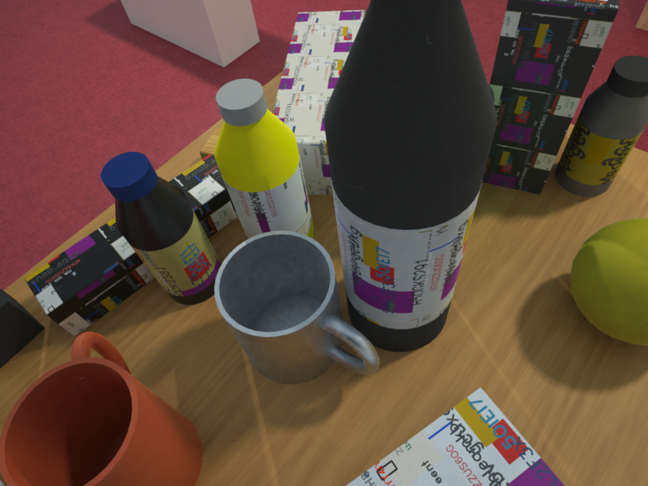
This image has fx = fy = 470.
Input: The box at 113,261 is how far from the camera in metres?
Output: 0.363 m
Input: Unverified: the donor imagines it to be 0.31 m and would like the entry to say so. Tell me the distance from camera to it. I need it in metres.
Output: 0.363 m
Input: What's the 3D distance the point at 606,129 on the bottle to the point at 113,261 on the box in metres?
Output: 0.385 m
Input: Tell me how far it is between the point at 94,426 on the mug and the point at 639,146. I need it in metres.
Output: 1.476 m
